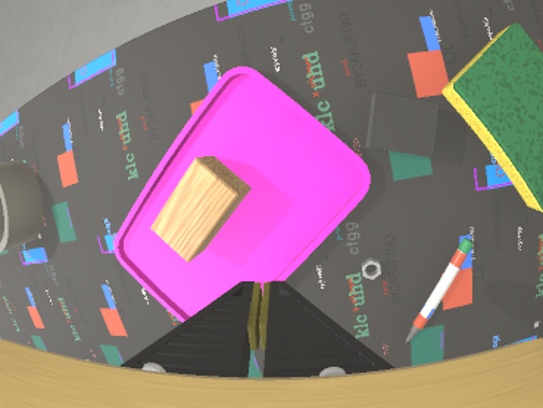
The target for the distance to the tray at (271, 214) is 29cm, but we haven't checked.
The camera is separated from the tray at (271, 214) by 22cm.
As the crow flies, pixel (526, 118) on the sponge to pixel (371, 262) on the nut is 14cm.
